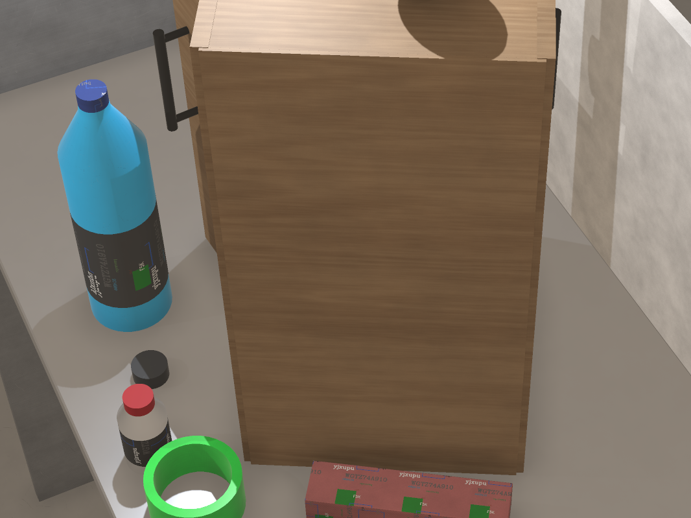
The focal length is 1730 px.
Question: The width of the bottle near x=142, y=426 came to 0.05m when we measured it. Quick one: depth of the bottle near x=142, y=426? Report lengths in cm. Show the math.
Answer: True span ≈ 5.0 cm (from the question)
Edge pixels: (119, 433), (168, 423)
Span in pixels = √((168 − 119)² + (433 − 423)²) = 50 px
Depth = focal length × true span / span in pixels = 1730 × 5.0 / 50 = 173.0 cm
